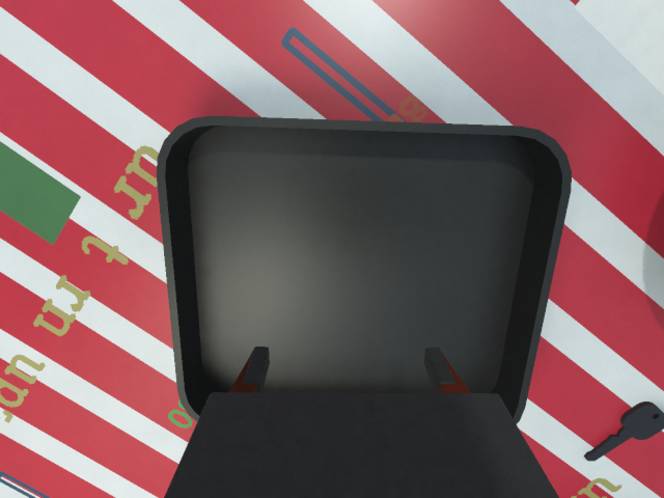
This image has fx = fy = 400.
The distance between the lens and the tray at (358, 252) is 22.4 centimeters.
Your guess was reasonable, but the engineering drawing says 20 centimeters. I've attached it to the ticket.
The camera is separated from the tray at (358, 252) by 20 centimeters.
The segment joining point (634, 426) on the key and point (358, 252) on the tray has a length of 18.5 centimeters.
